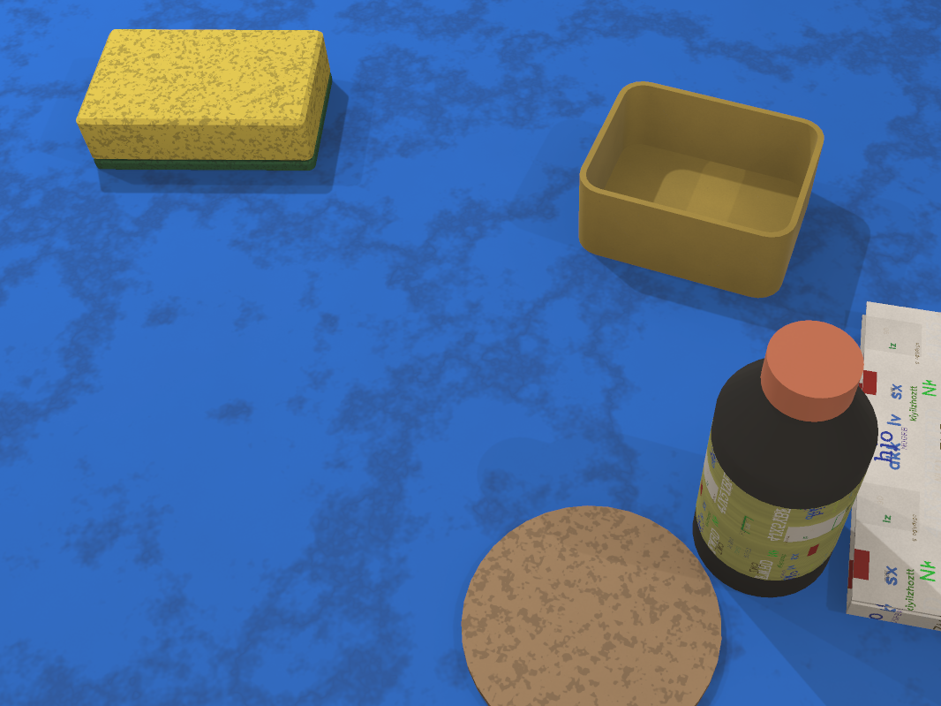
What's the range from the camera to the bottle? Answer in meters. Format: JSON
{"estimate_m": 0.358}
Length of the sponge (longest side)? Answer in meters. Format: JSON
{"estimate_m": 0.116}
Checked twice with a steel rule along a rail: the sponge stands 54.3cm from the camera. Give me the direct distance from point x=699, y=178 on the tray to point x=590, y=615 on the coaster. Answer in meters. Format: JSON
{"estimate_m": 0.236}
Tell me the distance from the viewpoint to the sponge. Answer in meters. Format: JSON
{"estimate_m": 0.543}
